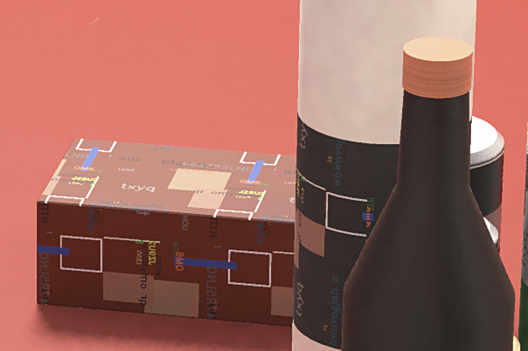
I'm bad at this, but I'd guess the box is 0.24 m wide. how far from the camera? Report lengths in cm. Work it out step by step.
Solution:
Real span ~ 14.0 cm
Opposite edges: (37, 220), (294, 241)
Span in the image = sqrt((294 - 37)**2 + (241 - 220)**2) = 258 px
Focal length ~ 4490 px
Depth = focal length * real span / span in the image = 4490 * 14.0 / 258 = 243.6 cm
